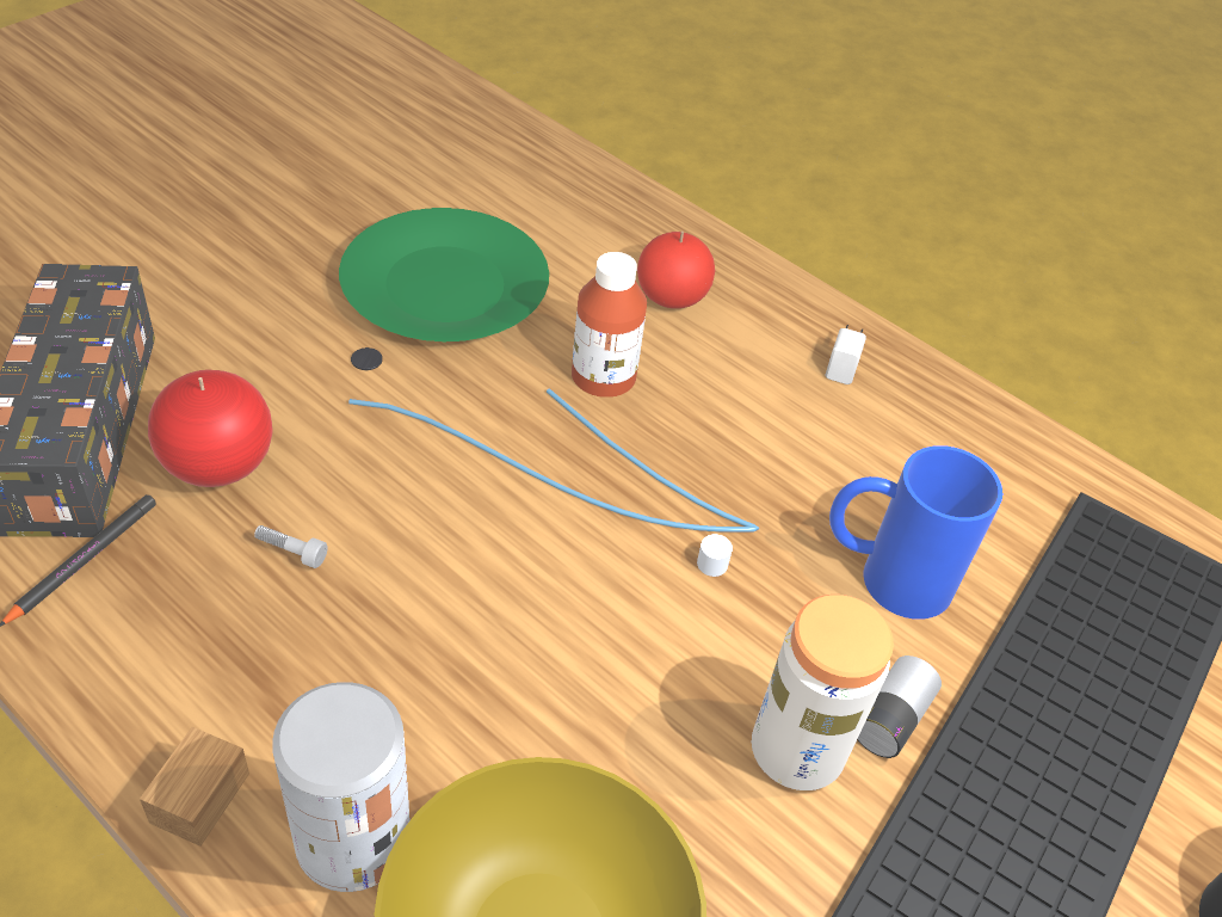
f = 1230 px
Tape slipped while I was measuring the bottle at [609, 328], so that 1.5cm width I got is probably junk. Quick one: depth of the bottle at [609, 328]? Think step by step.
Actual span ≈ 5.1 cm
Edges: (577, 321), (643, 327)
Apparent span = √((643 − 577)² + (327 − 321)²) = 66 px
Distance from the camera = focal length × actual span / apparent span = 1230 × 5.1 / 66 = 95.0 cm
